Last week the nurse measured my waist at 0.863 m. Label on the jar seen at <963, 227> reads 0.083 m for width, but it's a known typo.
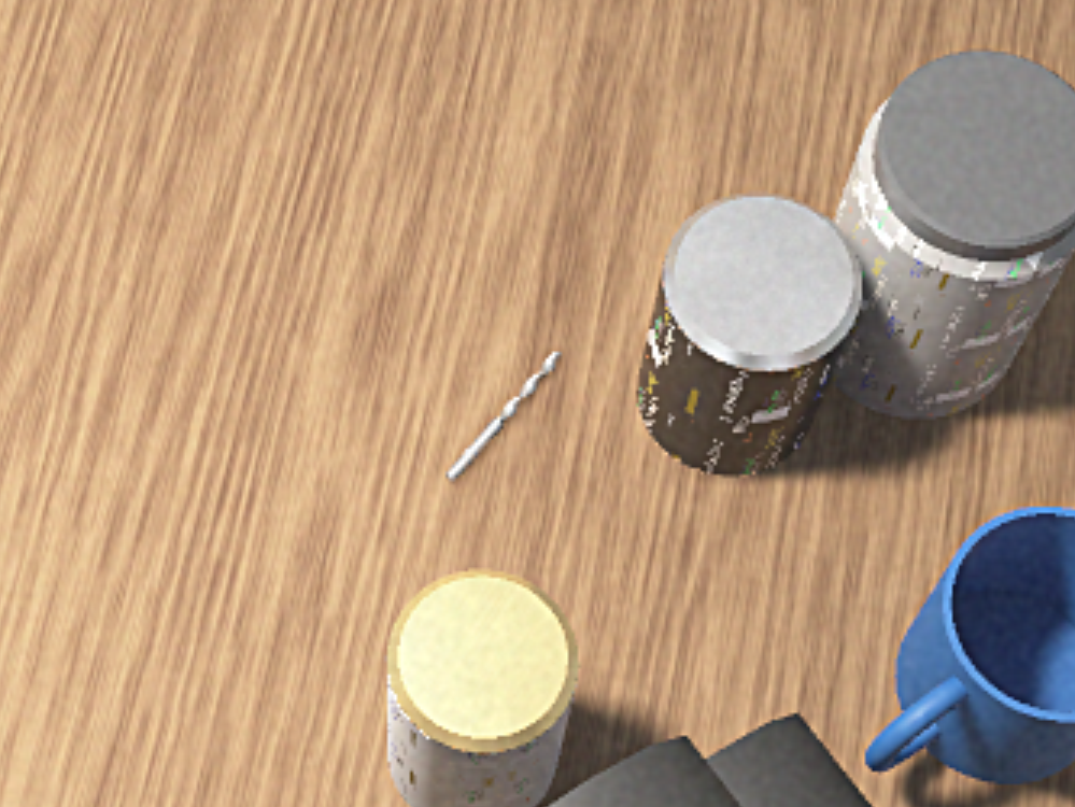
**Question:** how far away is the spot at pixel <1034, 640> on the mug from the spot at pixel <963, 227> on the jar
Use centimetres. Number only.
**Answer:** 18.7

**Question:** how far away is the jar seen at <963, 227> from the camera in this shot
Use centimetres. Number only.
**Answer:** 84.1

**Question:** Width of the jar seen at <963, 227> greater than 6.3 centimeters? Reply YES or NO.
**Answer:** YES

